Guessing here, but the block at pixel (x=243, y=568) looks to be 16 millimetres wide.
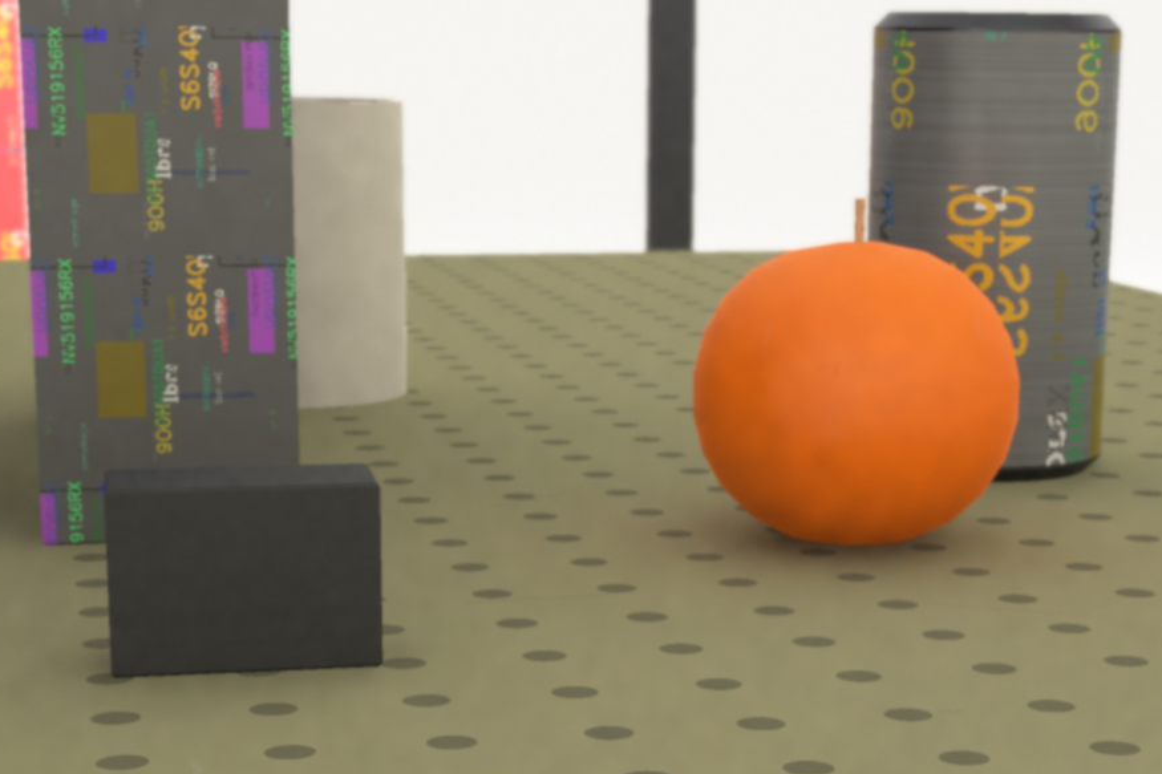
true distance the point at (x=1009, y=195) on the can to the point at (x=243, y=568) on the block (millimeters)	268
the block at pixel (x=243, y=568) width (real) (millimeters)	49
